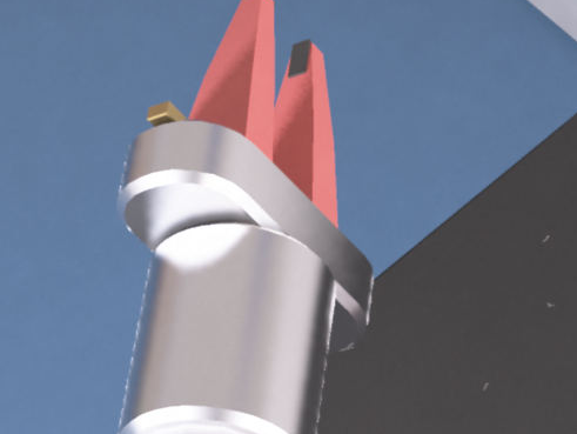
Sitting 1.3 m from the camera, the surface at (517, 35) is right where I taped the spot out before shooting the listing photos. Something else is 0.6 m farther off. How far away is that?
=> It works out to 1.9 m.
